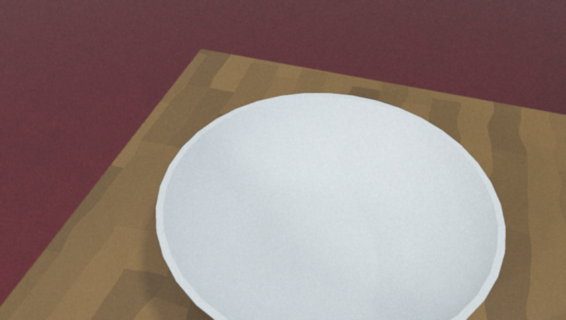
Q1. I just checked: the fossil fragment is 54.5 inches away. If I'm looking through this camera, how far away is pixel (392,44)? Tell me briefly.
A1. Pixel (392,44) sits 74 inches from the camera.

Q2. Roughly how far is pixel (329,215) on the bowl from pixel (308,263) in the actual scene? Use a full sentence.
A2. The segment joining pixel (329,215) on the bowl and pixel (308,263) has a length of 1.3 inches.

